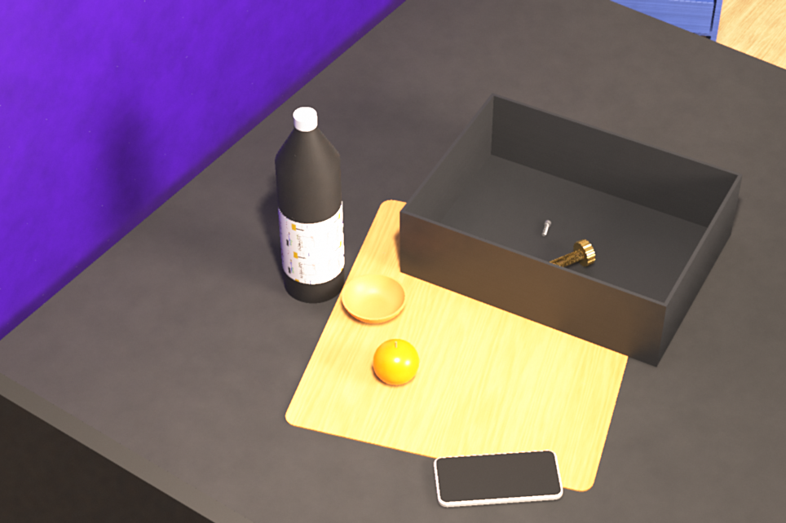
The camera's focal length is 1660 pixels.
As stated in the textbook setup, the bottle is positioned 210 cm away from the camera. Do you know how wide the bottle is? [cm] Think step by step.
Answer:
Distance from the camera = 210.0 cm, as given
Opposite edges: (278, 206), (341, 204)
Apparent size = √((341 - 278)² + (206 - 204)²) = 63 px
Physical size = distance from the camera × apparent size / focal length = 210.0 × 63 / 1660 = 8.0 cm
